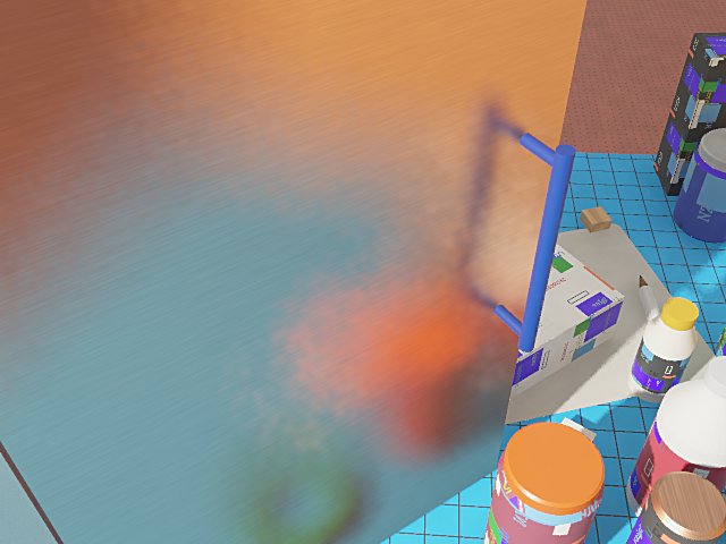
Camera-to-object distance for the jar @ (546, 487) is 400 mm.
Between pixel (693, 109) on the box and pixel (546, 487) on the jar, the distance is 421 mm.
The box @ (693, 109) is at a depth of 673 mm.
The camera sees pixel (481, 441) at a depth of 484 mm.
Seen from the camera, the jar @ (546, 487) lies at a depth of 400 mm.
